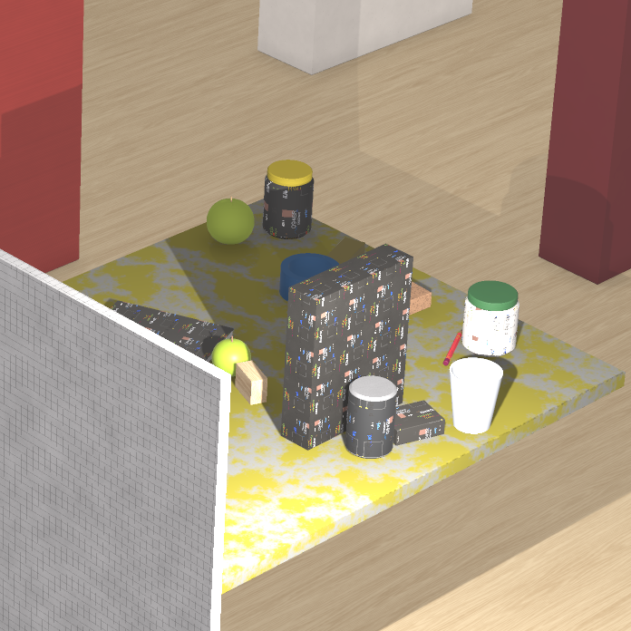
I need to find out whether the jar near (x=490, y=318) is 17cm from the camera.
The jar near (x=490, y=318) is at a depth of 528cm.
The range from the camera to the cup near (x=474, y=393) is 506cm.
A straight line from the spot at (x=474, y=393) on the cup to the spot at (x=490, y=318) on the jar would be 25cm long.
